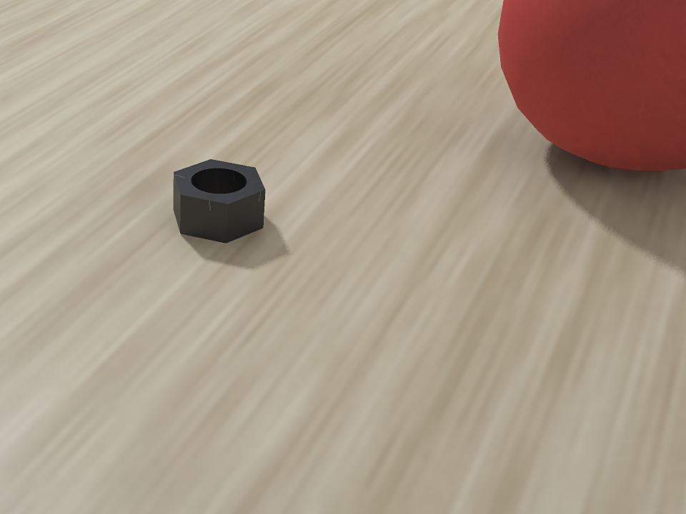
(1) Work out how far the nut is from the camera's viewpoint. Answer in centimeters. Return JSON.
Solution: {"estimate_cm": 23.7}
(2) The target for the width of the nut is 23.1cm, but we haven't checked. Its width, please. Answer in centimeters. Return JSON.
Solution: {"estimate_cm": 2}
